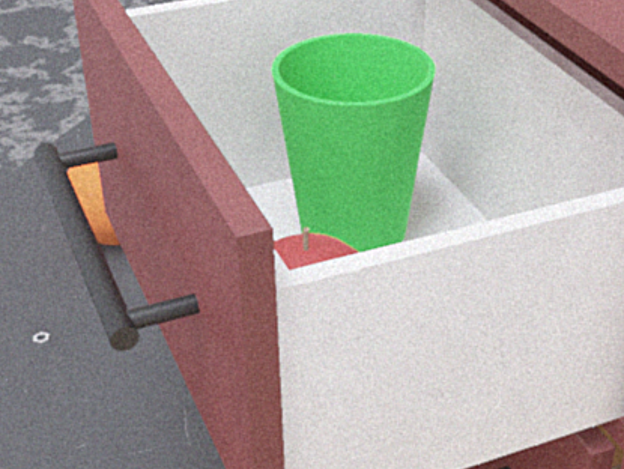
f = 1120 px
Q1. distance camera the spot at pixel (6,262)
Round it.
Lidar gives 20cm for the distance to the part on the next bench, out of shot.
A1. ~86cm

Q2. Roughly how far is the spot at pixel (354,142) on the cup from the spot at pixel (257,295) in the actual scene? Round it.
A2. ~17cm

